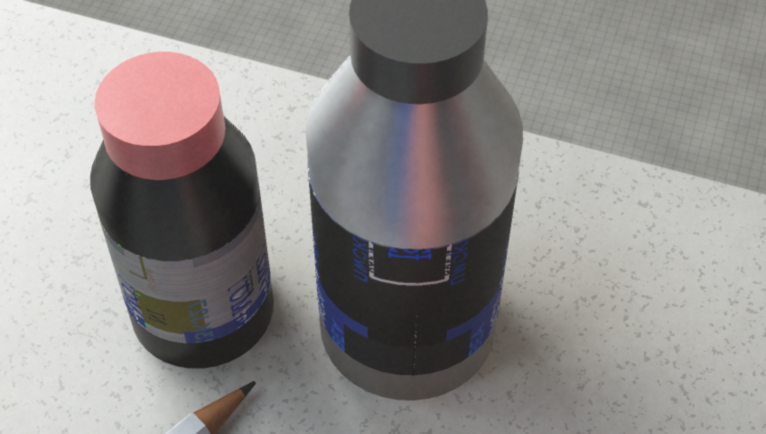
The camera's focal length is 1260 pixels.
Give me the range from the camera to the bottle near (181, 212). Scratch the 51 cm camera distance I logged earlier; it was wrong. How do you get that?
Actual size ≈ 4.1 cm
Endpoints: (103, 231), (259, 187)
Apparent size = √((259 - 103)² + (231 - 187)²) = 162 px
Distance = focal length × actual size / apparent size = 1260 × 4.1 / 162 = 31.9 cm
